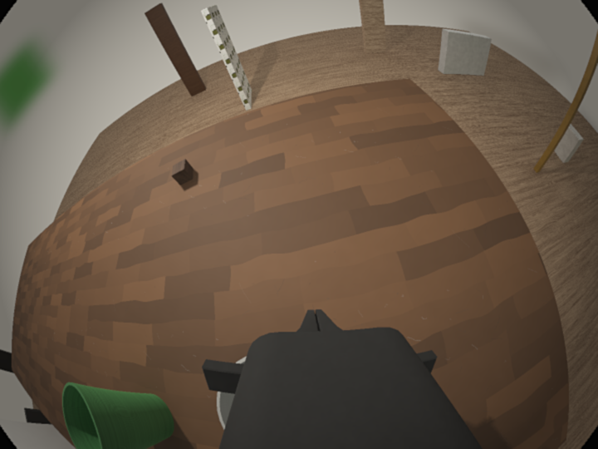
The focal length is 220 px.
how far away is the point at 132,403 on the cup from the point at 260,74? 296.9 cm.
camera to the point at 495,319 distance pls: 15 cm.
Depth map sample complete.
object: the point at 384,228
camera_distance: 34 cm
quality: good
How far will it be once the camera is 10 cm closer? 24 cm.
